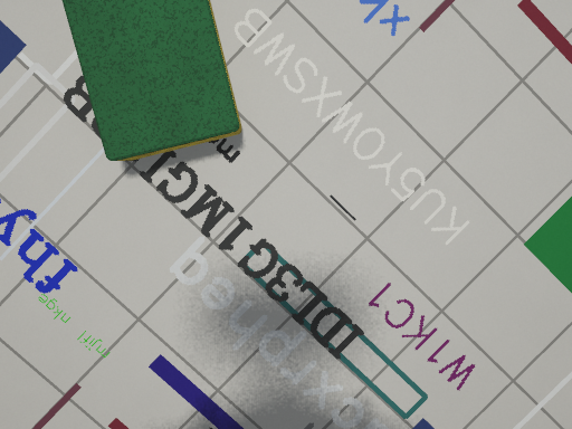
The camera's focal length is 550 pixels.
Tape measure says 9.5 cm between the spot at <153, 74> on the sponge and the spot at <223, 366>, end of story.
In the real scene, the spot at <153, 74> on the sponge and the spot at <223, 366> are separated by 9.5 cm, point to point.
